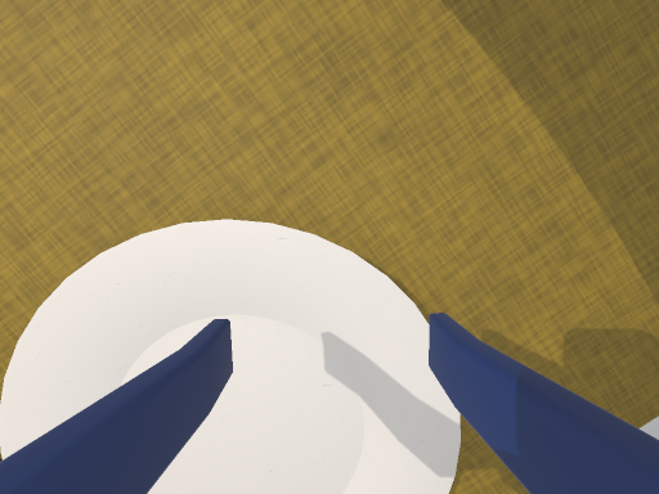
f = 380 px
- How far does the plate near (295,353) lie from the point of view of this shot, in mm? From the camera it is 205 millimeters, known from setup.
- 205 millimeters
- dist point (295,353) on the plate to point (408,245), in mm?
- 85 millimeters
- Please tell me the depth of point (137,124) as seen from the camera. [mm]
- 186 millimeters
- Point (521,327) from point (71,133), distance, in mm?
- 258 millimeters
